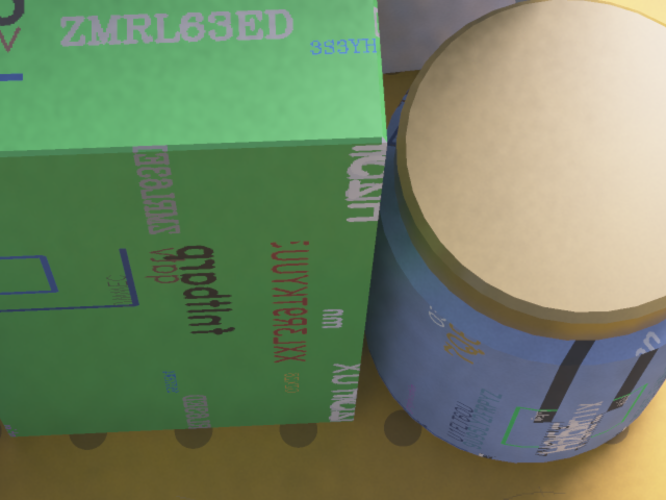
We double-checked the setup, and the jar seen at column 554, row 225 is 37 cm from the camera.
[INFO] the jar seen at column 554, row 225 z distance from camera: 37 cm
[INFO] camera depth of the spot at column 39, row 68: 30.5 cm
